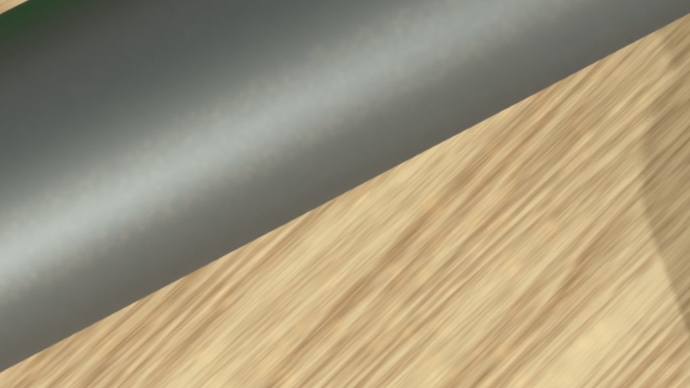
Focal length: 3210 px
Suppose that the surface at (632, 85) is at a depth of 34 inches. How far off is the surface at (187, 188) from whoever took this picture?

20.8 inches

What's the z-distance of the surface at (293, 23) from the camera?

20.8 inches

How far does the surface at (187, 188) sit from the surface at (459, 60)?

2 inches

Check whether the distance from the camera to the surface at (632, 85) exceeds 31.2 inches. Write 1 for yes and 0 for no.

1

